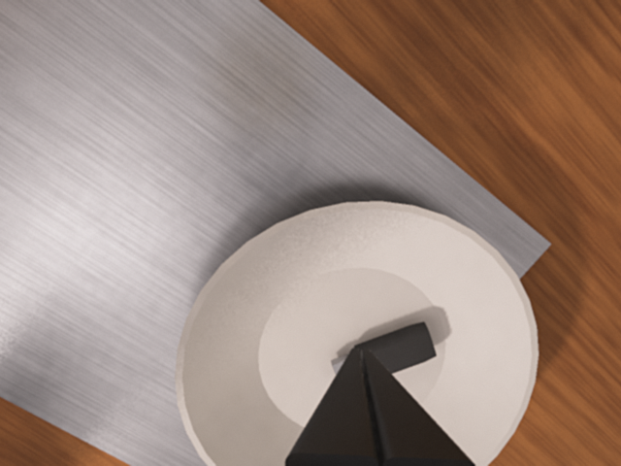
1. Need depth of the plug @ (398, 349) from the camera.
223 millimetres
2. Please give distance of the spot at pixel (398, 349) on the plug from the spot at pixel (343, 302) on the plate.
31 millimetres
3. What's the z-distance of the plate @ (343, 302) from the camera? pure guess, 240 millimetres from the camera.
223 millimetres
